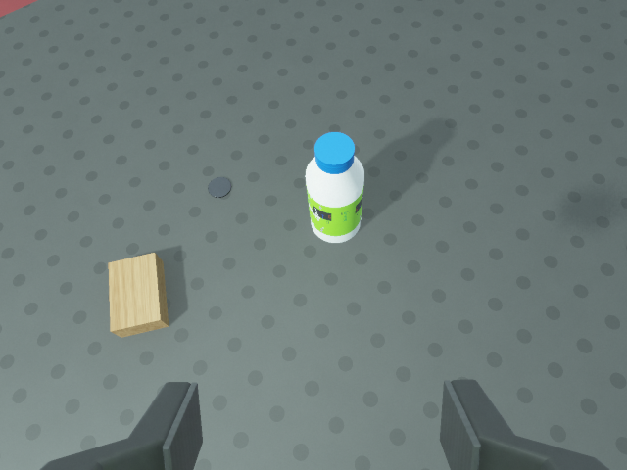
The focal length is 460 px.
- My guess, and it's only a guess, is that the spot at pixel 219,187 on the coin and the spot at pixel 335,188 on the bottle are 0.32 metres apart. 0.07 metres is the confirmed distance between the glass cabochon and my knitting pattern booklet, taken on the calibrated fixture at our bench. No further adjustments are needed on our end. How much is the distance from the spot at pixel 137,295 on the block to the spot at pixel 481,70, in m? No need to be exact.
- Around 0.44 metres
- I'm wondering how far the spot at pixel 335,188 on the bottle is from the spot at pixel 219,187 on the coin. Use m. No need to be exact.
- Around 0.16 metres
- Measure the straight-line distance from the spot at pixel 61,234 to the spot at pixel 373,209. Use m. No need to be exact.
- Around 0.31 metres
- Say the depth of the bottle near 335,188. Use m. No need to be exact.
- Around 0.36 metres
